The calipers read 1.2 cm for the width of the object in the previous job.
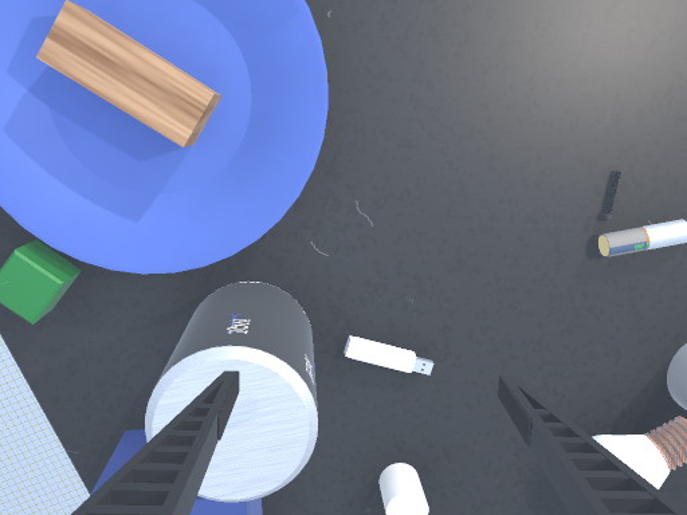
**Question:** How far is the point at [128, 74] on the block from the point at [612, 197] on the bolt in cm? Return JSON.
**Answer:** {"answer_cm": 27.6}

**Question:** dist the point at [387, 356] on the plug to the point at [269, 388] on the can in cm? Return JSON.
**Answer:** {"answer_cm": 12.3}

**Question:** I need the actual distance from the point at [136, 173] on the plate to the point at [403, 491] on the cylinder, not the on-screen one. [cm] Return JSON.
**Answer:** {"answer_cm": 24.1}

